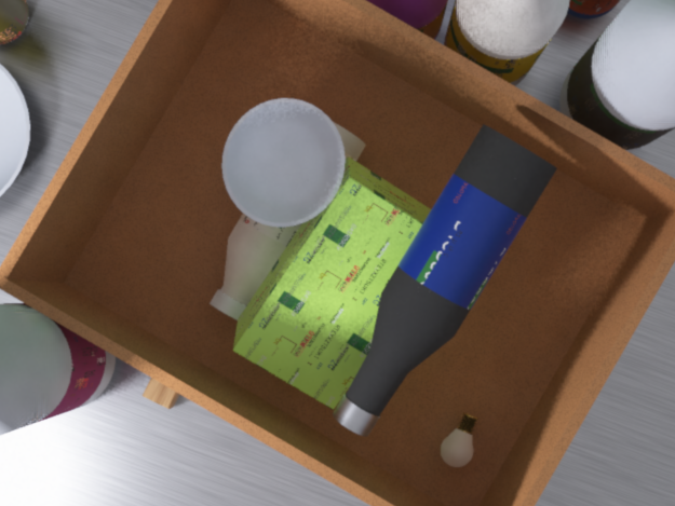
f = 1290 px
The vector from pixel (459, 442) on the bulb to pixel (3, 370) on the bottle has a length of 39 cm.
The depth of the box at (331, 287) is 94 cm.
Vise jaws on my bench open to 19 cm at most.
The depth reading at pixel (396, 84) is 106 cm.
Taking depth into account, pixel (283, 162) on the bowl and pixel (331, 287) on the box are 10 cm apart.
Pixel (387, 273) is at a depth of 94 cm.
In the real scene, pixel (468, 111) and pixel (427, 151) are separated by 5 cm, point to point.
